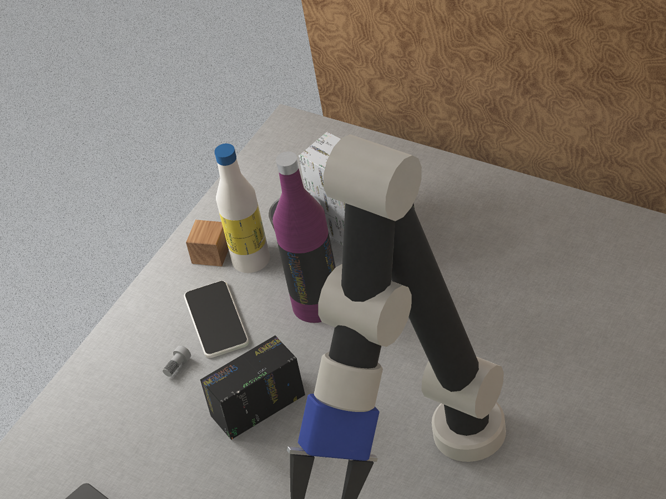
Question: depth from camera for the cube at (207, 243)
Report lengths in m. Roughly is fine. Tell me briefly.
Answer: I'd estimate 2.9 meters.

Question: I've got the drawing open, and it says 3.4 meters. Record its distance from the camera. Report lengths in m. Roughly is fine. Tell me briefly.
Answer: From what you told me, 3.4 meters.

